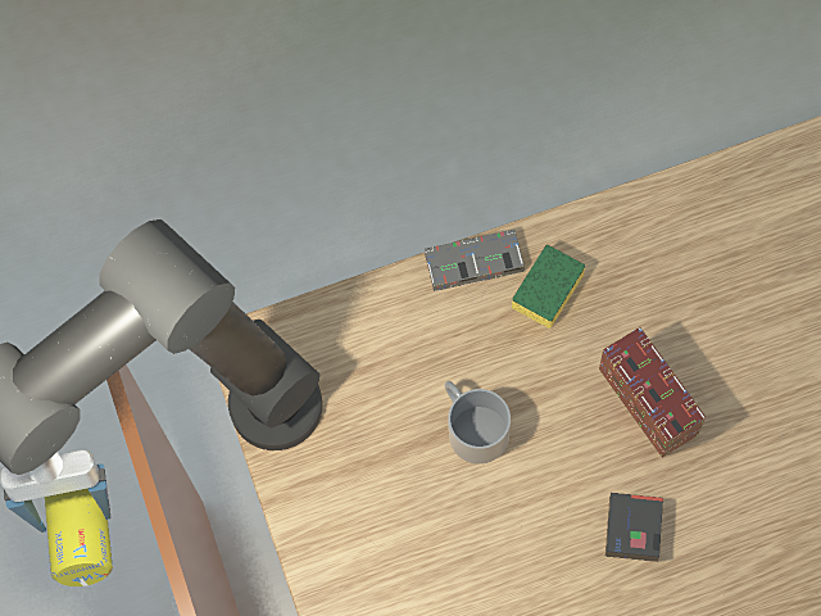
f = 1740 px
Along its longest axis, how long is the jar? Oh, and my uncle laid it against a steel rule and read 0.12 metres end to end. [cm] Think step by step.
Physical span = 12.0 cm (your figure)
Answer: 12.0 cm
